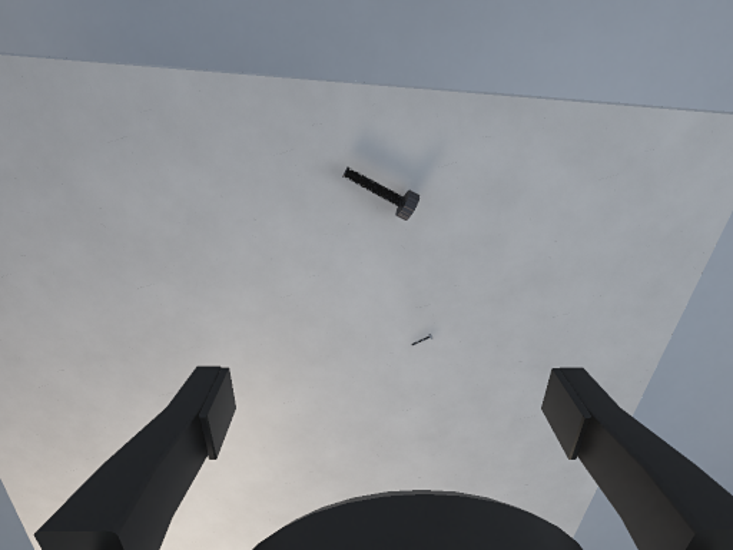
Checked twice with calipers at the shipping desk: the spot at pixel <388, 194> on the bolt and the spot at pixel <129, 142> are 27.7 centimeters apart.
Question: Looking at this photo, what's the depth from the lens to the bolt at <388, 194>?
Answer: 41.9 centimeters

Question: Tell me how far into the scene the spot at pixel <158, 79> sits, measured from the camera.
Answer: 39.2 centimeters

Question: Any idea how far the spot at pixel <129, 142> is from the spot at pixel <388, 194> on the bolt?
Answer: 27.7 centimeters

